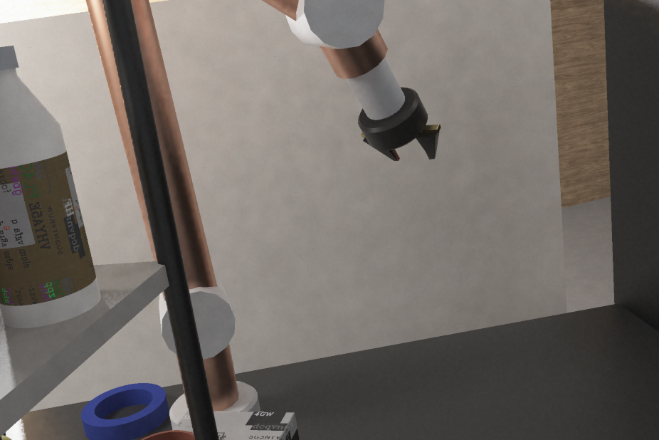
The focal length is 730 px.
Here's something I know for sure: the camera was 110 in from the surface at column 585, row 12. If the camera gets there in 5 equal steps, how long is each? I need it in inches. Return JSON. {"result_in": 22}
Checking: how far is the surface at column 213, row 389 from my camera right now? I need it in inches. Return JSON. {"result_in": 26.4}
